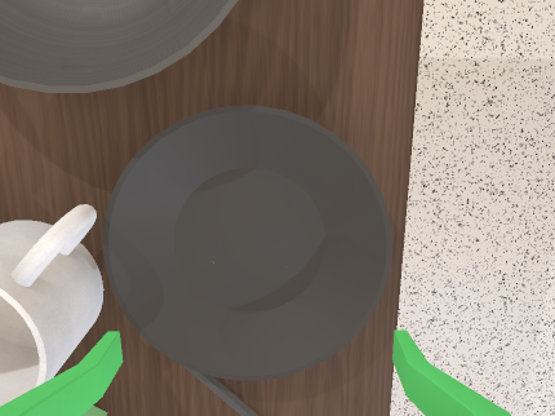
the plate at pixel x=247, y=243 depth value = 11 in
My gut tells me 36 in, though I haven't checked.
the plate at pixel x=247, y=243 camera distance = 11 in
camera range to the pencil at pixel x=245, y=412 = 12 in
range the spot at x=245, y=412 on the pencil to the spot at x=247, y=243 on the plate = 4 in
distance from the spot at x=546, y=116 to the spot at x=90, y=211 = 35 in
